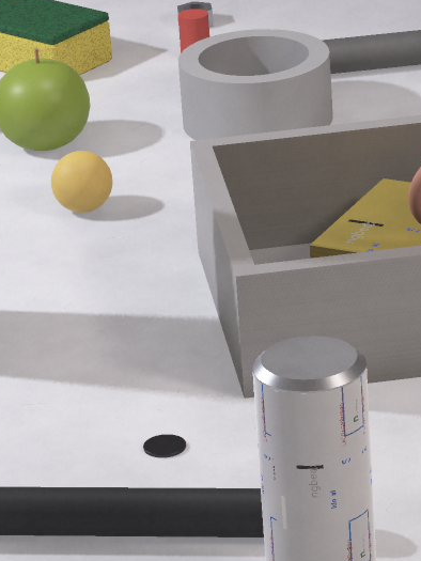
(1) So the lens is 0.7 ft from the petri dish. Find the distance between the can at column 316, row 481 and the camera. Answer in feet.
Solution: 4.3
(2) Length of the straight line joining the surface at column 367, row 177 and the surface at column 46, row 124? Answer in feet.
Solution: 0.9
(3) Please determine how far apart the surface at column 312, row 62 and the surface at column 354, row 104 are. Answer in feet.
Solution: 0.2
